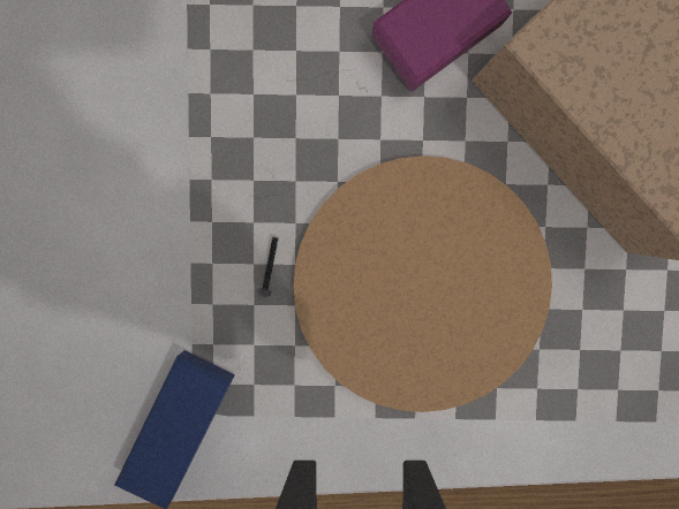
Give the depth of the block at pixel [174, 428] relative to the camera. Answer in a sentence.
The depth is 20.3 cm.
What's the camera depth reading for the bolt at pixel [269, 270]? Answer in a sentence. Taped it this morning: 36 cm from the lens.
The depth is 36 cm.
